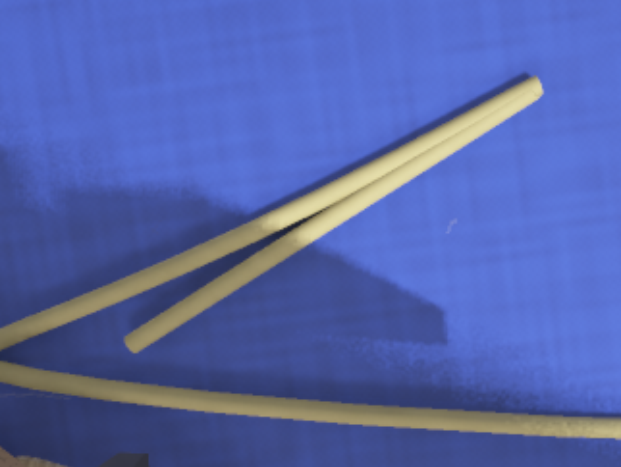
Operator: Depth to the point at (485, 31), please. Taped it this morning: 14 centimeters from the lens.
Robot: 14 centimeters
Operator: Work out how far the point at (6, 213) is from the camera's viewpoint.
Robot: approximately 15.4 centimeters
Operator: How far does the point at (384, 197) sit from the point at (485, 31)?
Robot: approximately 3.6 centimeters
